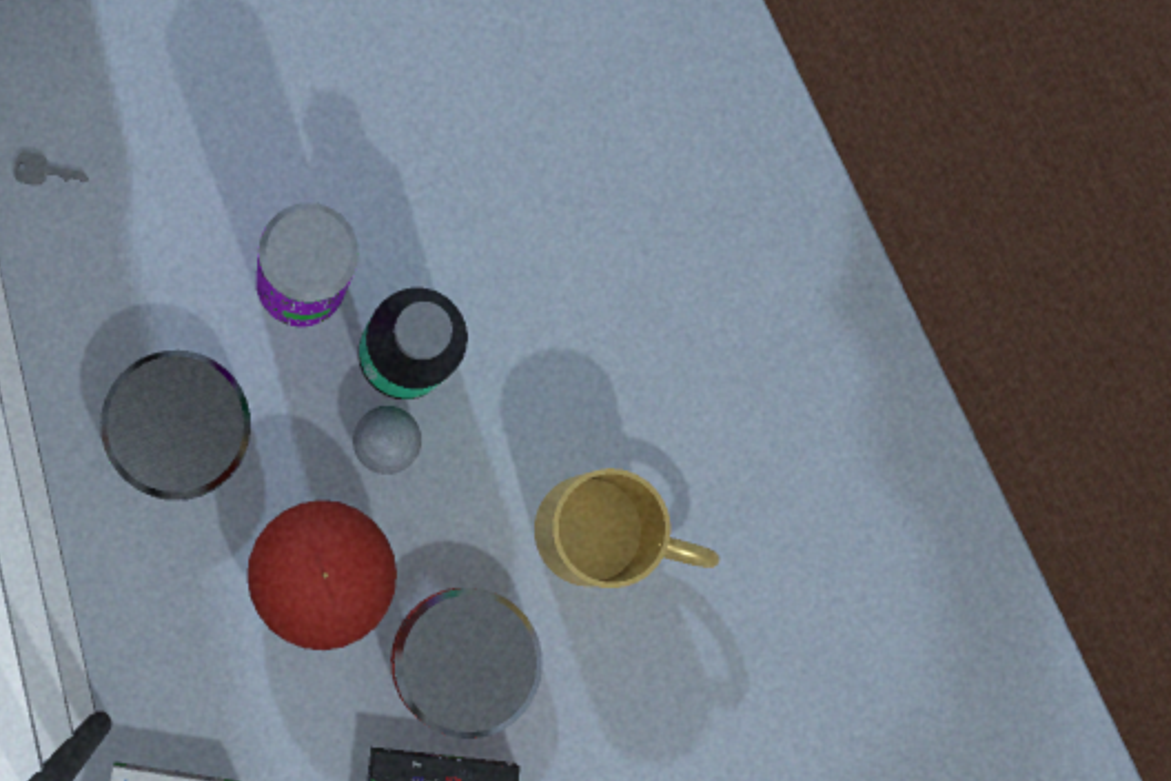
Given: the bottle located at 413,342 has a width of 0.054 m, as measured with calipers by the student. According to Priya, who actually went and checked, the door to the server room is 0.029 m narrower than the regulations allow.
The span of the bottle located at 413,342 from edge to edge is 0.054 m.
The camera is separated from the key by 1.291 m.
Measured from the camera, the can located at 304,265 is 1.169 m away.
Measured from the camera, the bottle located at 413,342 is 1.173 m away.
